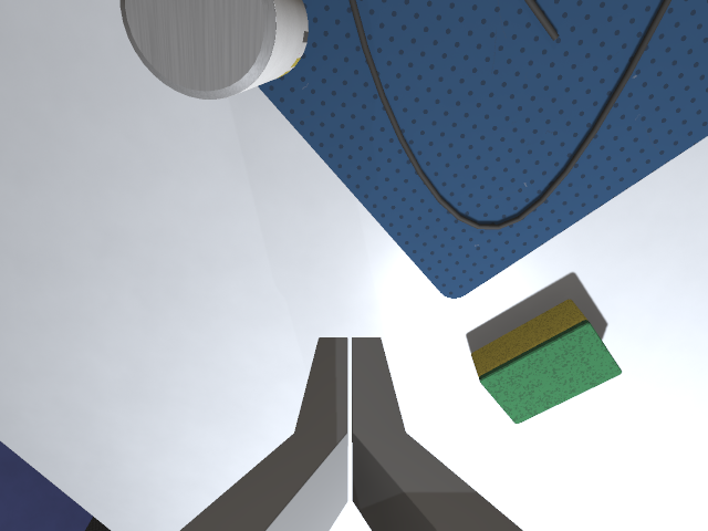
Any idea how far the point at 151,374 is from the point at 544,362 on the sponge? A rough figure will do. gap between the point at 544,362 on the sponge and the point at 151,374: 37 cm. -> 37 cm.
